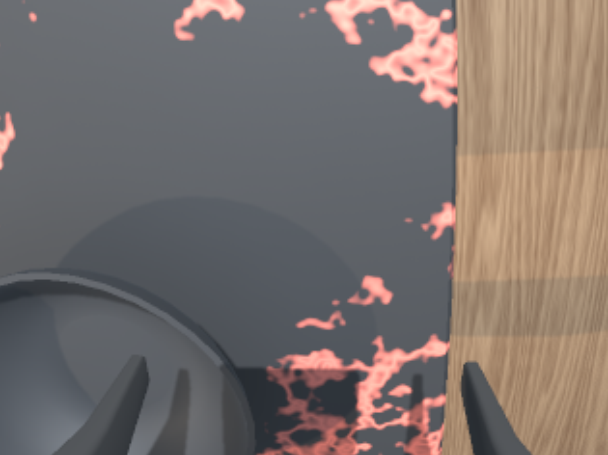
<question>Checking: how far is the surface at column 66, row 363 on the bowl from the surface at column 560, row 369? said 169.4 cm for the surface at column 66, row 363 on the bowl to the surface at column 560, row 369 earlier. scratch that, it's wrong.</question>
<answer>Approx. 125.4 cm</answer>
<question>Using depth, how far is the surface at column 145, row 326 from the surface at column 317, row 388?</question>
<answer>Approx. 8.3 cm</answer>
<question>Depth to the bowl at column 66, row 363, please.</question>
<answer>Approx. 28.3 cm</answer>
